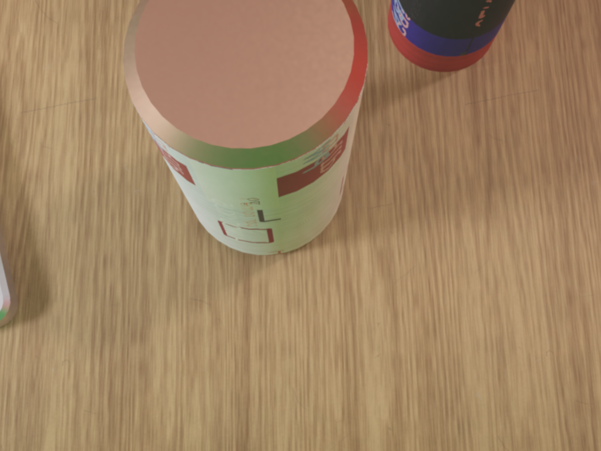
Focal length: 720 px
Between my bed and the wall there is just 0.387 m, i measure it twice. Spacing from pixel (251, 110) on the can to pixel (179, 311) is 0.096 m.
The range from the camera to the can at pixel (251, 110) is 0.133 m.
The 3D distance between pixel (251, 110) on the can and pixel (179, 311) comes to 0.096 m.
